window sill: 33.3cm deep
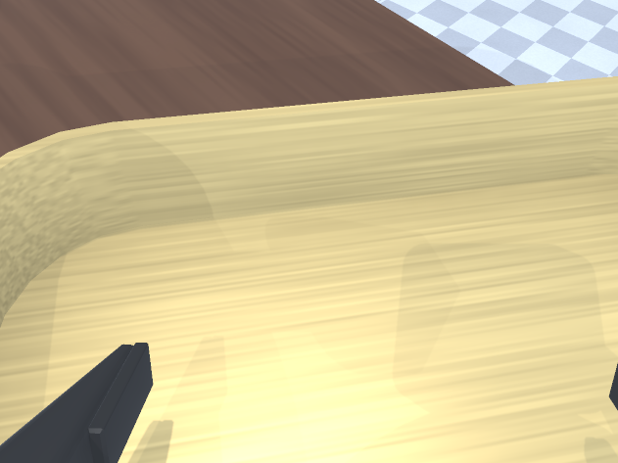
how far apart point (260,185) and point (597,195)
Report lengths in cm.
10.1

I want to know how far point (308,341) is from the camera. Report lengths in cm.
14.1

